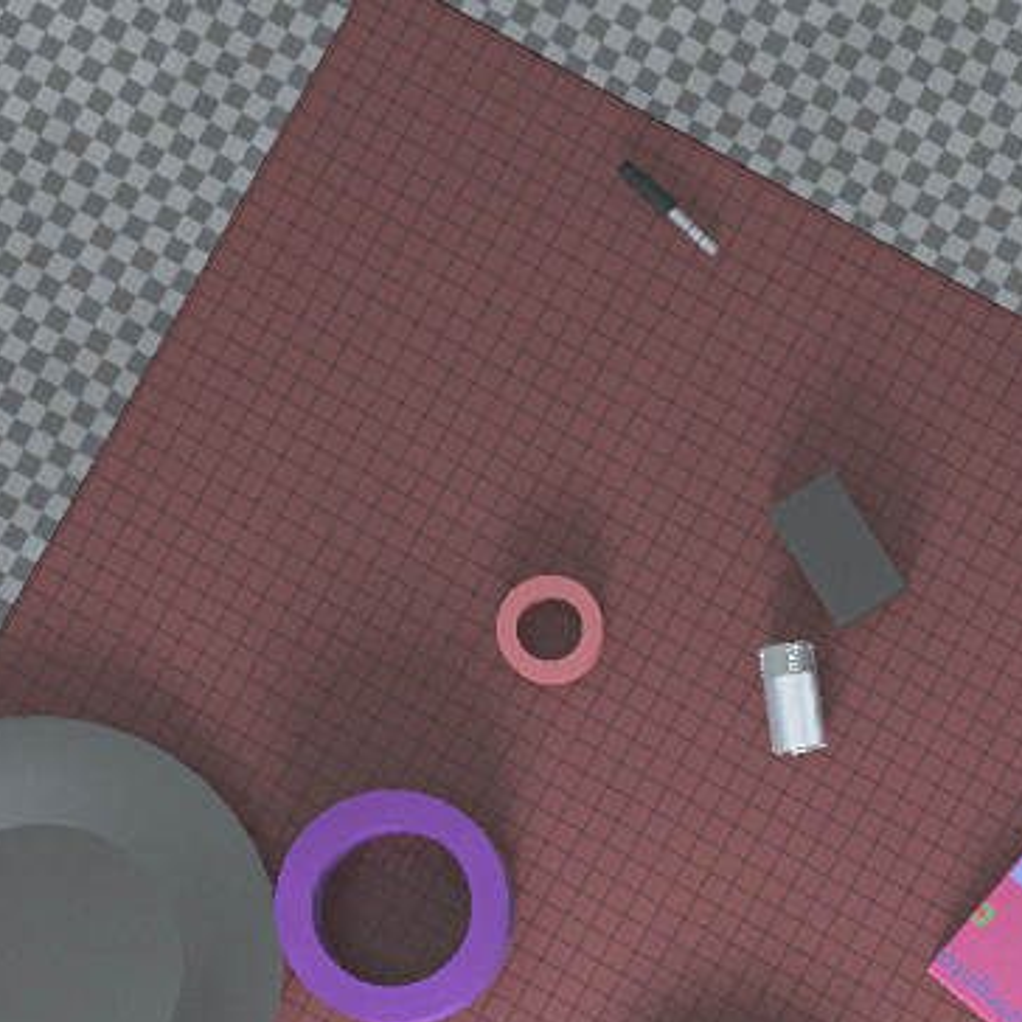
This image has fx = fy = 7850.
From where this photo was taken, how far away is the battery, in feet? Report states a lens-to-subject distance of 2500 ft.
It looks closer to 12.2 ft, so I'd double-check that 2500 ft.

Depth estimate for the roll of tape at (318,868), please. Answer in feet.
About 12.1 ft.

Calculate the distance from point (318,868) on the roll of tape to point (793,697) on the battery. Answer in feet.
About 0.8 ft.

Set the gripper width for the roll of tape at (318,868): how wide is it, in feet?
About 0.4 ft.

